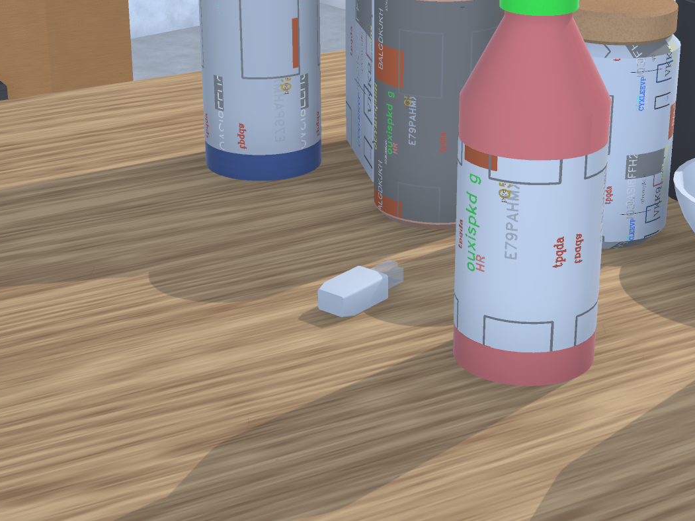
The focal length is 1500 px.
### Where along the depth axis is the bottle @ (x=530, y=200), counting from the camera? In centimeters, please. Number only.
57

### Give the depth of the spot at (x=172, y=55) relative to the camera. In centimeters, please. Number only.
442.3

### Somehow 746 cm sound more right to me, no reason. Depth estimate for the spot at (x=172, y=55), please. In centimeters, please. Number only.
442.3

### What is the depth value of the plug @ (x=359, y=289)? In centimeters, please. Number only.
66

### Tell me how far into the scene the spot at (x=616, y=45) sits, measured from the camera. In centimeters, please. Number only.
69.2

